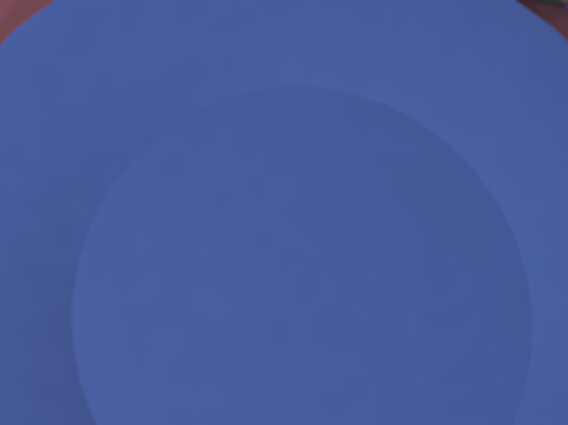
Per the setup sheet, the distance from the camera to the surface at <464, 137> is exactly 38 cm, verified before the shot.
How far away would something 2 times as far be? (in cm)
76
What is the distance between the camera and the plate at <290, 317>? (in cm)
35.5
